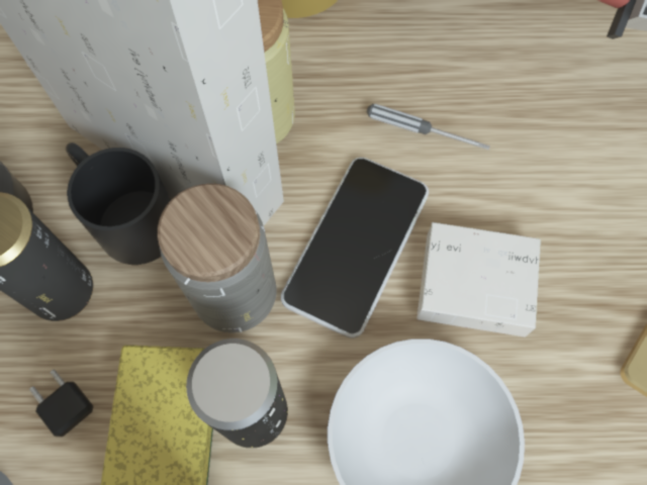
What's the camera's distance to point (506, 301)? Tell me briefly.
Point (506, 301) has a depth from the camera of 523mm.
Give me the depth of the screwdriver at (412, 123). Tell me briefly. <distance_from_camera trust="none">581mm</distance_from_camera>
The camera depth at the screwdriver at (412, 123) is 599mm.
